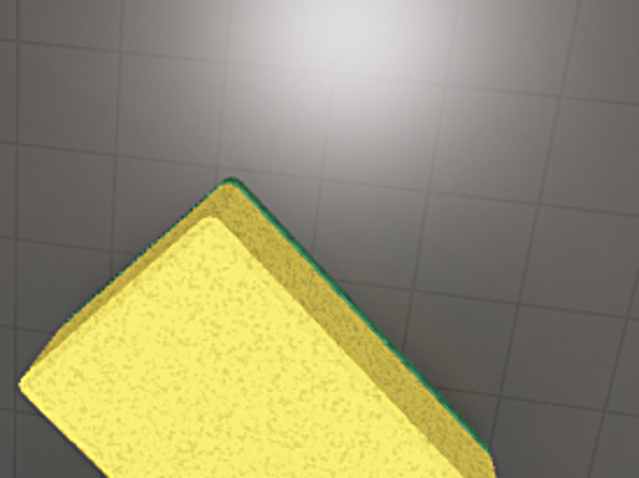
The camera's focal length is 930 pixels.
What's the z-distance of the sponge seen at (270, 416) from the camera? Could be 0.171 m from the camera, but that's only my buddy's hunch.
About 0.208 m from the camera.
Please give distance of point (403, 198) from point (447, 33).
About 0.04 m apart.
